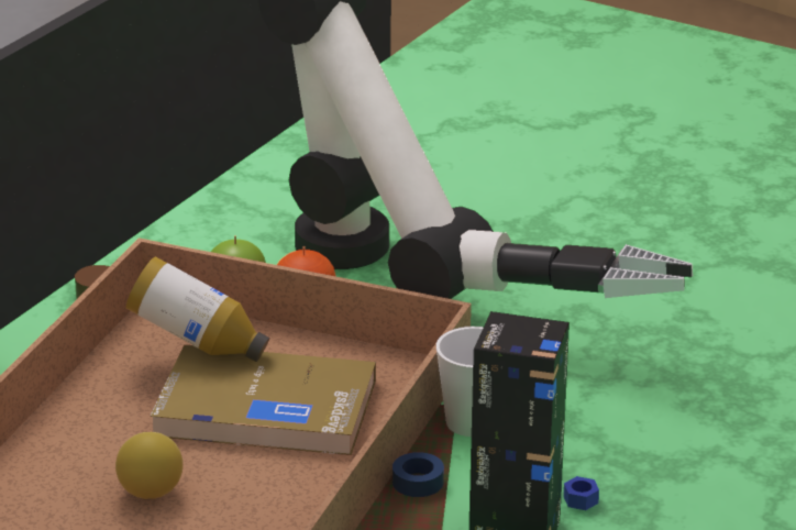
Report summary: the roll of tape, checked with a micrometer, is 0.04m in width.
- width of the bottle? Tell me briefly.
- 0.05m wide.
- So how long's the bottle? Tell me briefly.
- 0.12m.
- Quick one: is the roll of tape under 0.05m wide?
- Yes.
